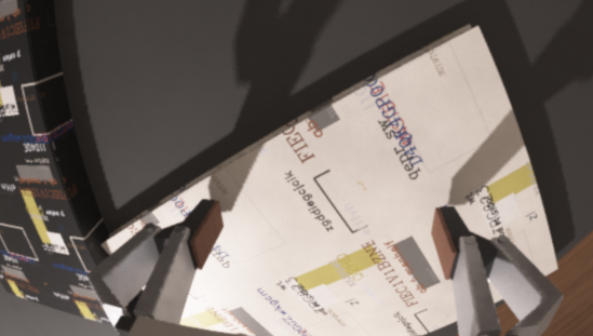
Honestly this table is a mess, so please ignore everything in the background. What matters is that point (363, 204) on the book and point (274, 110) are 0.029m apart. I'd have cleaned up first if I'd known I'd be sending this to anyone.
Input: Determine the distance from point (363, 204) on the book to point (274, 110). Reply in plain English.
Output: From point (363, 204) on the book to point (274, 110) it is 0.029m.
